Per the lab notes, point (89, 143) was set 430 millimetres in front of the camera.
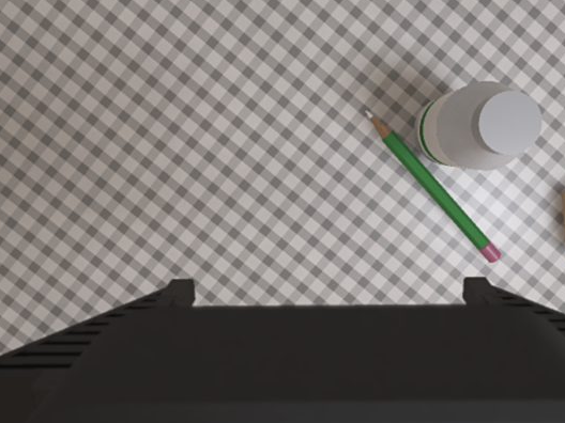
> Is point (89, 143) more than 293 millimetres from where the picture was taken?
Yes
